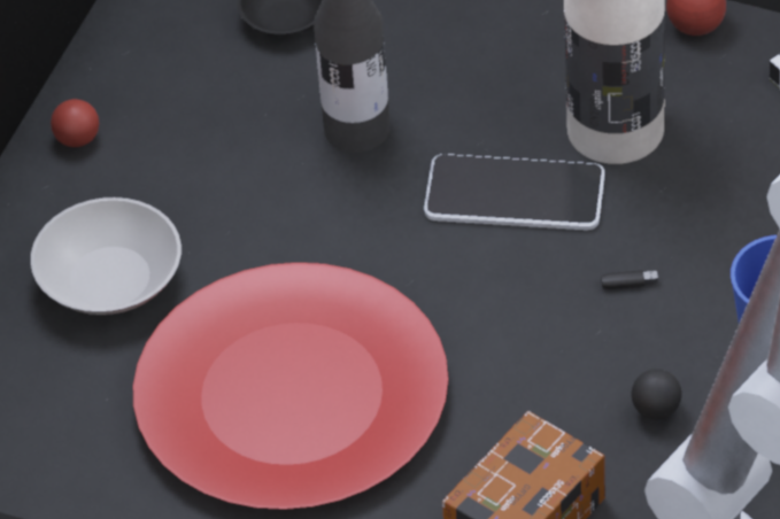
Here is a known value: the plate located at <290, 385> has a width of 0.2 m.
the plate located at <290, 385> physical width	0.2 m
